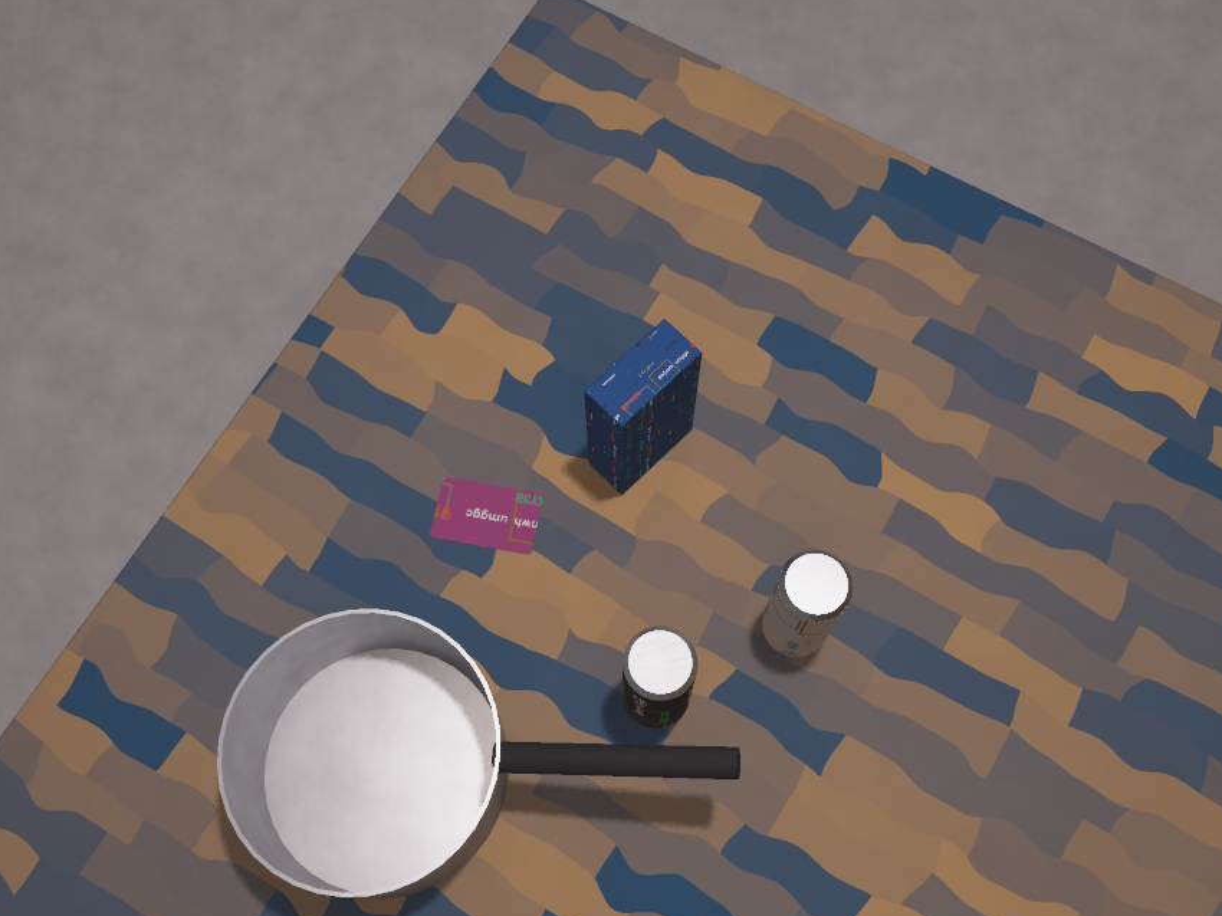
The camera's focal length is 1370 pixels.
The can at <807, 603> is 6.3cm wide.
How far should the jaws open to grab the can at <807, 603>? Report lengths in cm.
6.3cm, going by the figure you gave.

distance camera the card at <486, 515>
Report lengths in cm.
The depth is 148.3cm.

